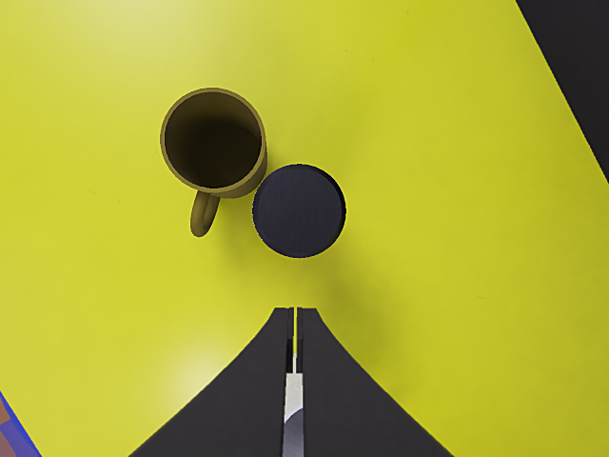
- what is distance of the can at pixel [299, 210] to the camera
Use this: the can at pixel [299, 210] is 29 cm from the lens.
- The can at pixel [299, 210] has a depth from the camera of 29 cm.
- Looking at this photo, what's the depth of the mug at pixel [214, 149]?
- The range from the camera to the mug at pixel [214, 149] is 40 cm.
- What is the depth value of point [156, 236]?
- Point [156, 236] is at a depth of 40.3 cm.
